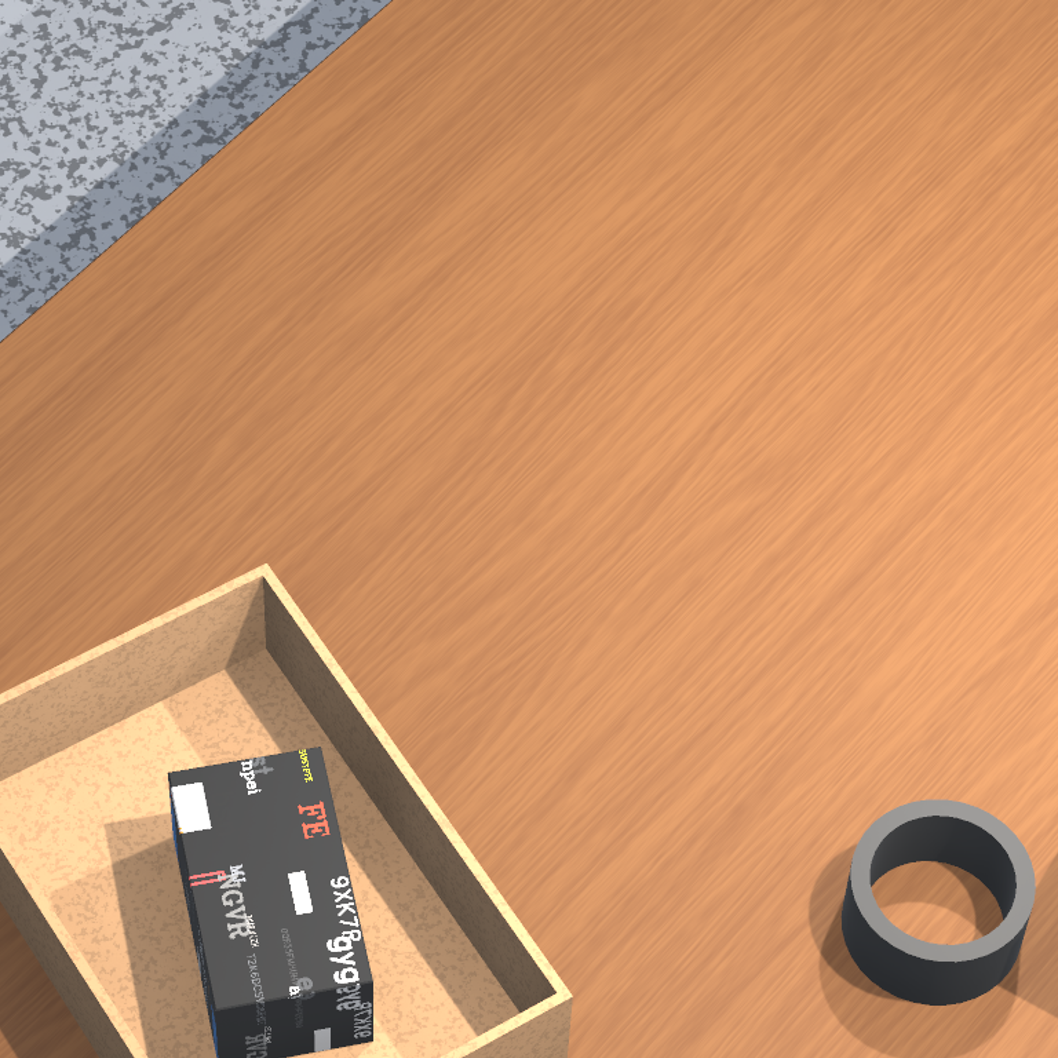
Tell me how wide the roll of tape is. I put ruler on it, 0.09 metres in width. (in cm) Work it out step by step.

Physical size ≈ 9.0 cm (given)
Answer: 9.0 cm
